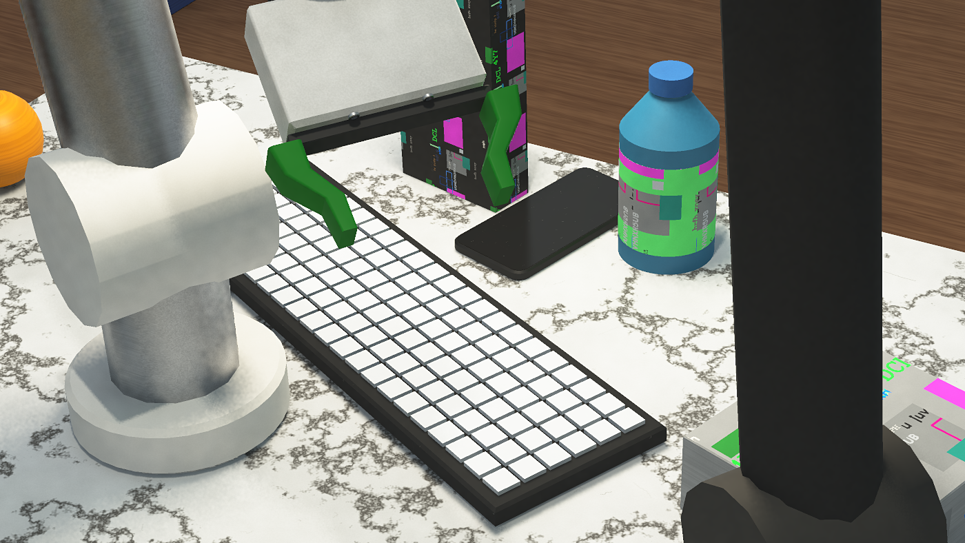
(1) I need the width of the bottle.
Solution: 0.067 metres
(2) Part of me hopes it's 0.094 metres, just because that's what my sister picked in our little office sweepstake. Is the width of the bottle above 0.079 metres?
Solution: no
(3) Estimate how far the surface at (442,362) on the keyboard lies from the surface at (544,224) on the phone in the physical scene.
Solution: 0.193 metres
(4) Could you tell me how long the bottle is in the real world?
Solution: 0.151 metres
